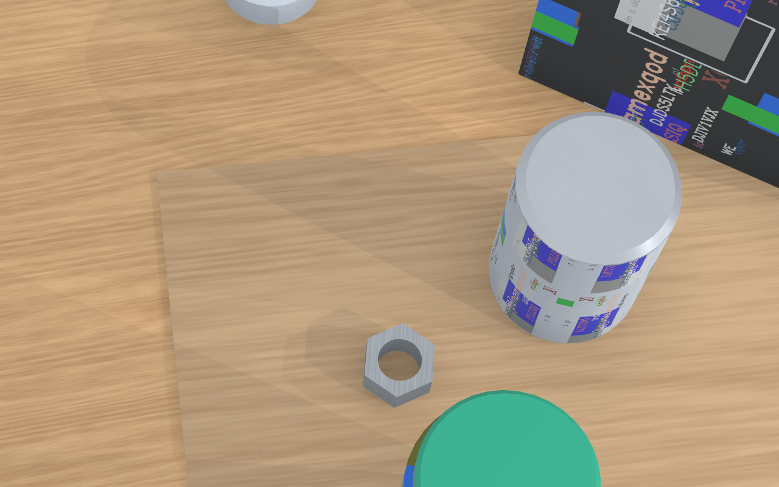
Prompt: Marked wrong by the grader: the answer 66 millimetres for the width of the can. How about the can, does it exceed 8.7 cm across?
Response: No.

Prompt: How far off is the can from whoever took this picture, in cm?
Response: About 77.9 cm.

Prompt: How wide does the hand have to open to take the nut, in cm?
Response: About 3.2 cm.

